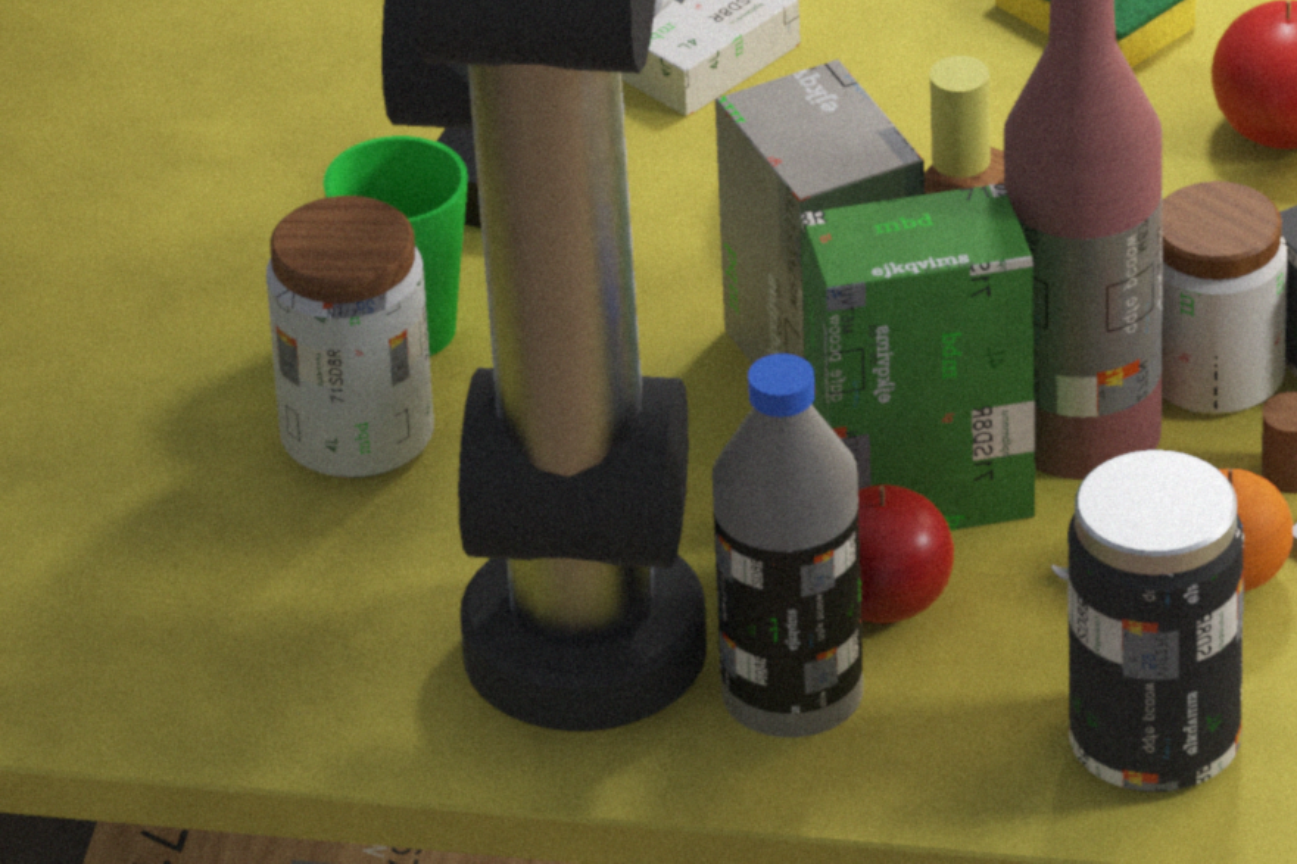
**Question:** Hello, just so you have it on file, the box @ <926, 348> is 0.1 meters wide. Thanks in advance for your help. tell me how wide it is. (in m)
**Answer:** 0.1 meters

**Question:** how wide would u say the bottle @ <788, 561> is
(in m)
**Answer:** 0.06 meters wide.

